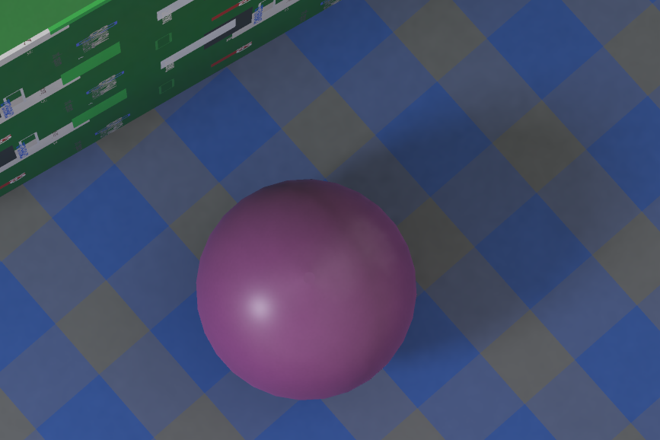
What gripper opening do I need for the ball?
5.6 cm
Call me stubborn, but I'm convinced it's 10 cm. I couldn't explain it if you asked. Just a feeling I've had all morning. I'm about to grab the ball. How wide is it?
5.6 cm
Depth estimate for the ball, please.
89 cm
